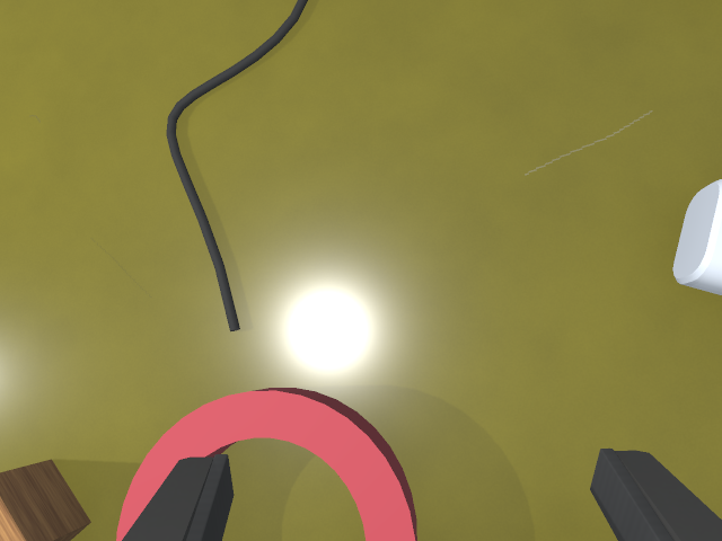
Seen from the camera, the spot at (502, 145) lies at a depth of 21.3 centimetres.
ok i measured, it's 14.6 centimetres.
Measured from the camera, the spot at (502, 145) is 14.6 centimetres away.
